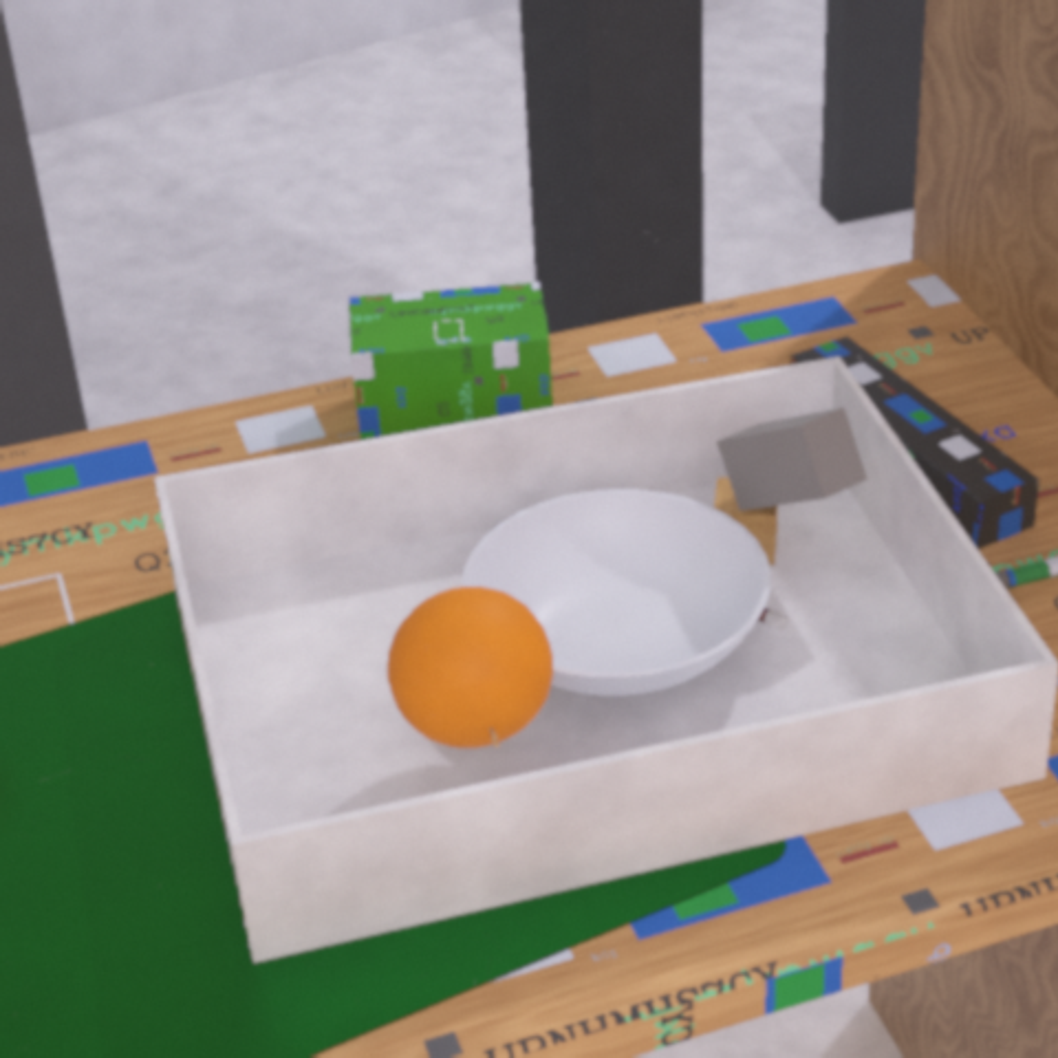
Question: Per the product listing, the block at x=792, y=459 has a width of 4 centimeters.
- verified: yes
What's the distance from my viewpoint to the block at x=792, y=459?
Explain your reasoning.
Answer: True size ≈ 4.0 cm (your figure)
Opposite edges: (779, 419), (804, 501)
Size in the image = √((804 − 779)² + (501 − 419)²) = 86 px
Focal length ≈ 2180 px
Distance = focal length × true size ÷ size in the image = 2180 × 4.0 ÷ 86 = 101.4 cm
